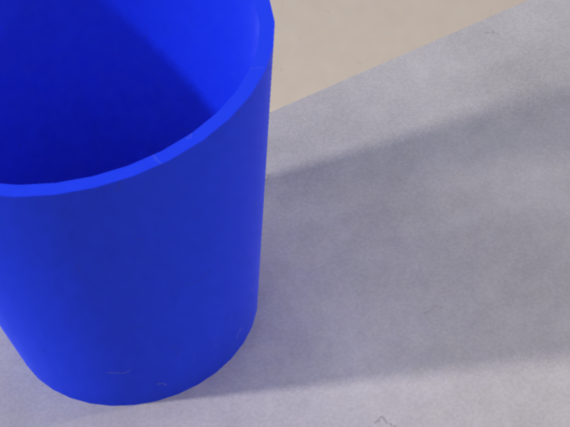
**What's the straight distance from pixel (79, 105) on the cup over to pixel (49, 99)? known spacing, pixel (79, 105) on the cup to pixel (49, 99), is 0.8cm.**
0.8cm

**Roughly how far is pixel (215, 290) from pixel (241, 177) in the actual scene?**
3.1cm

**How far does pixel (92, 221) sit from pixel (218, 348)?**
6.8cm

